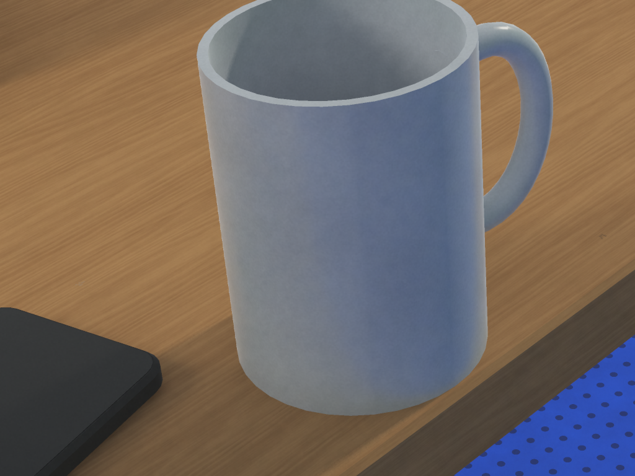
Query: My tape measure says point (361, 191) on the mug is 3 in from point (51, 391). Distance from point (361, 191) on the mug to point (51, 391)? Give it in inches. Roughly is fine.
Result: 3
